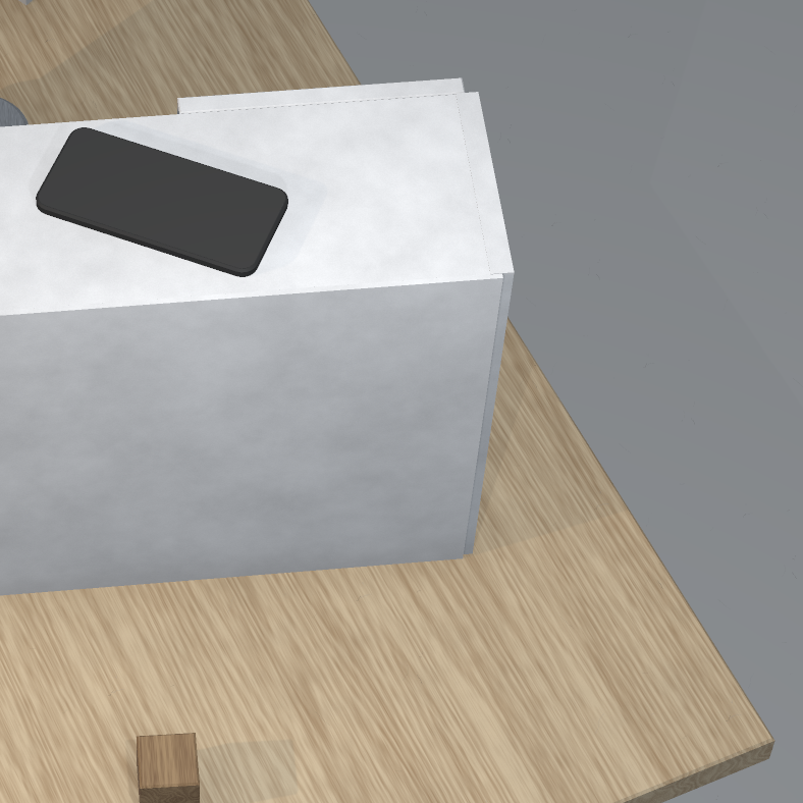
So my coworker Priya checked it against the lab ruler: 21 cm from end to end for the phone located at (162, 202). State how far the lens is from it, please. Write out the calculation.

Actual span = 21.0 cm (given)
Endpoints: (52, 165), (272, 237)
Apparent span = √((272 − 52)² + (237 − 165)²) = 231 px
Focal length ≈ 3220 px
Depth = focal length × actual span ÷ apparent span = 3220 × 21.0 ÷ 231 = 292.7 cm
